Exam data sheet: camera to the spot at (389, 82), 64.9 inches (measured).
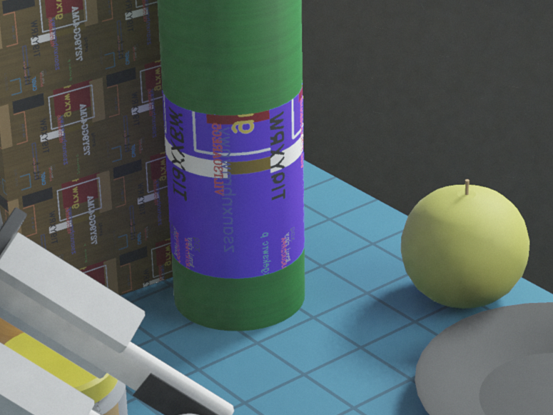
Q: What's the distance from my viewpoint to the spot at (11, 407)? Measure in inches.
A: 26.3 inches
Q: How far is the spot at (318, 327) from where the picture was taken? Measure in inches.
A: 44.1 inches
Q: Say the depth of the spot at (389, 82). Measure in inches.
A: 64.9 inches
